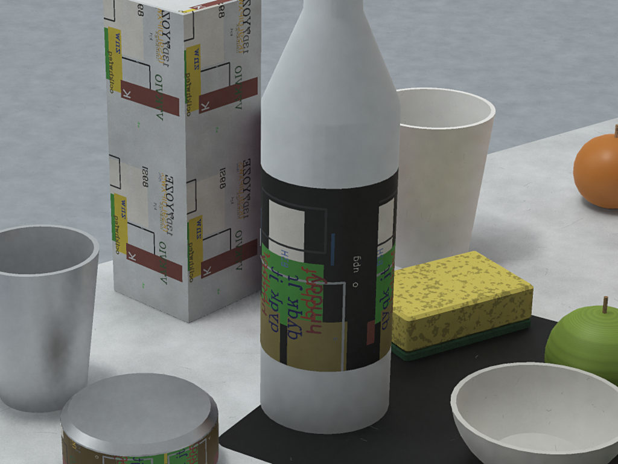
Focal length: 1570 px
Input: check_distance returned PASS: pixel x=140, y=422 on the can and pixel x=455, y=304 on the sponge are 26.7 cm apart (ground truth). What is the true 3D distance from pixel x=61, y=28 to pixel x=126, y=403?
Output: 472.9 cm
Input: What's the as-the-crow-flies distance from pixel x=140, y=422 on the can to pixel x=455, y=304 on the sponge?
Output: 26.7 cm
